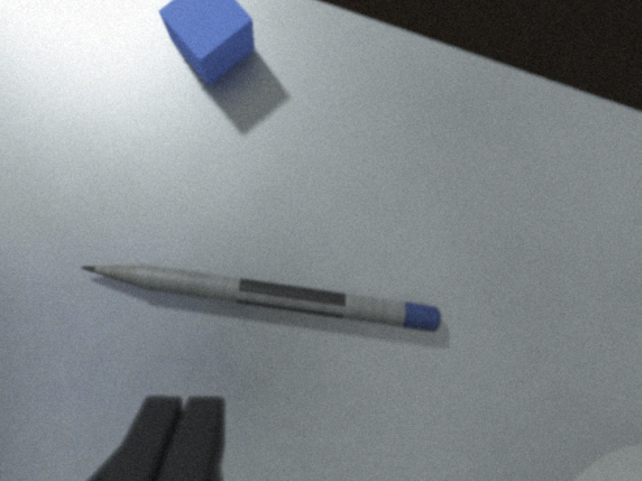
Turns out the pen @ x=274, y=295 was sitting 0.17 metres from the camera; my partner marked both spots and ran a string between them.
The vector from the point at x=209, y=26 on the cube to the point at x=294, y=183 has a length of 0.061 metres.
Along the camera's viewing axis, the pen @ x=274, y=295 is 0.17 metres out.
